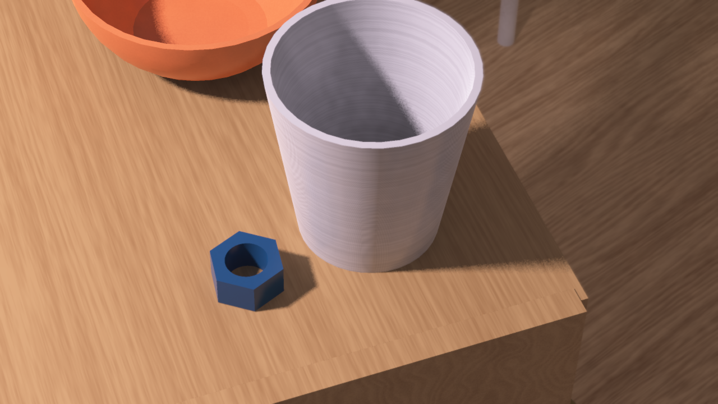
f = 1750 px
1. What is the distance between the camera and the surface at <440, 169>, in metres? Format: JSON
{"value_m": 0.638}
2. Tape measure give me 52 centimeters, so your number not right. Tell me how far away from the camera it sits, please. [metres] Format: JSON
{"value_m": 0.52}
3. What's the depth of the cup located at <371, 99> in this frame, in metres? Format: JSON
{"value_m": 0.563}
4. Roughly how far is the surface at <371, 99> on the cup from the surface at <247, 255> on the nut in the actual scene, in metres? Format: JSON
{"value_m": 0.064}
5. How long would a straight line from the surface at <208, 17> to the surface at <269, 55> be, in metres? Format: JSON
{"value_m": 0.111}
